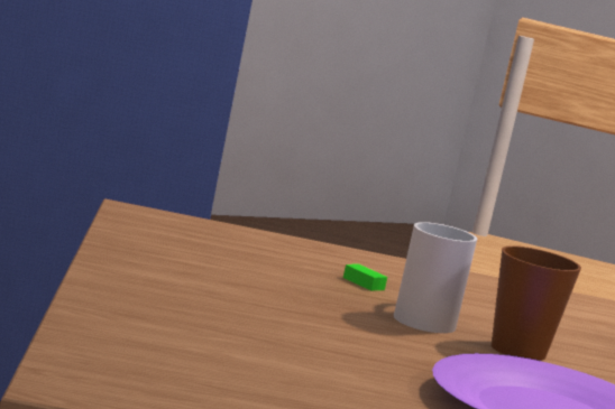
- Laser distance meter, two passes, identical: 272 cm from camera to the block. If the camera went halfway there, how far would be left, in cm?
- 136 cm
